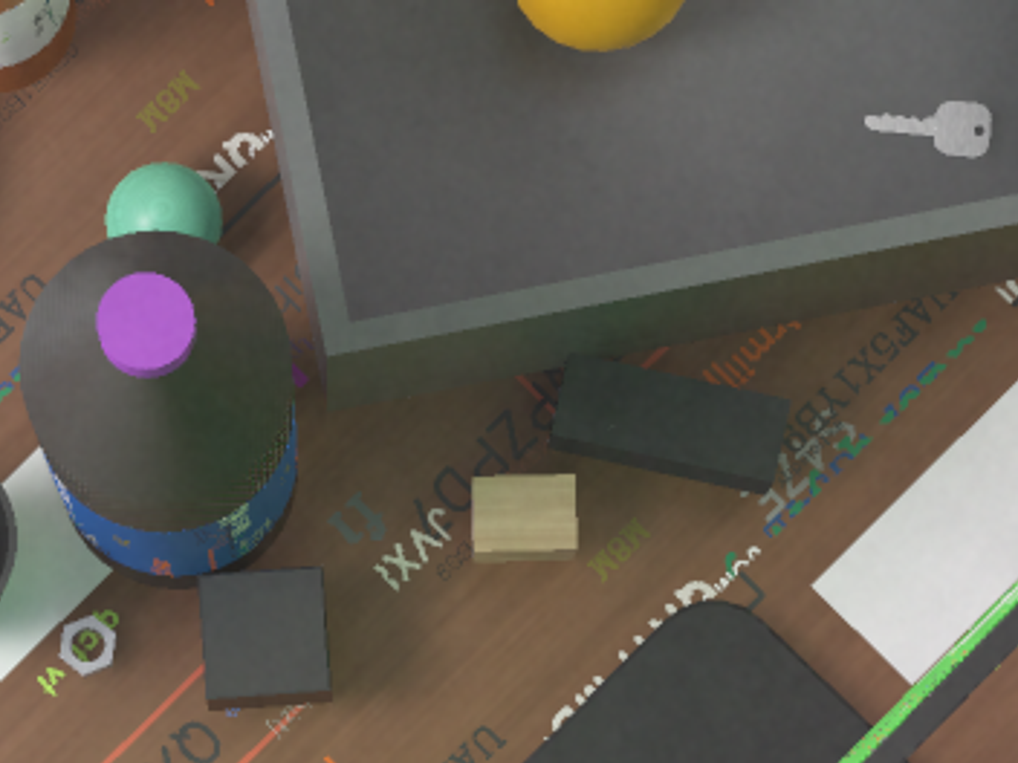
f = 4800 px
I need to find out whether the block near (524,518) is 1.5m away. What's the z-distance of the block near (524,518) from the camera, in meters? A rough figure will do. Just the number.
1.7
